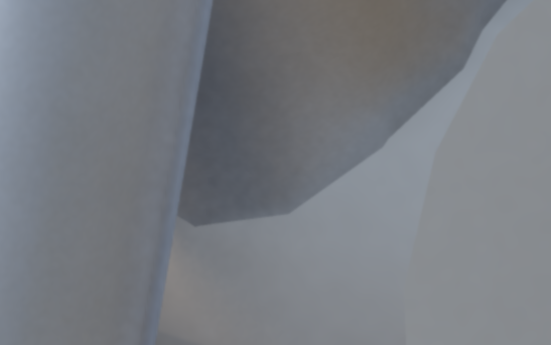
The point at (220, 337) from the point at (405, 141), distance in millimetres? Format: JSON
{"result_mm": 45}
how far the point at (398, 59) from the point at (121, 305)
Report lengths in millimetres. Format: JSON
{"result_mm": 113}
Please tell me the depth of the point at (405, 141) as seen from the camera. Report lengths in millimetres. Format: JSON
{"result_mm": 597}
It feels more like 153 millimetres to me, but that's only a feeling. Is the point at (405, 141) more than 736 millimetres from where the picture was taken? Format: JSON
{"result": false}
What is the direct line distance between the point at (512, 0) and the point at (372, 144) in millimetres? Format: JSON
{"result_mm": 29}
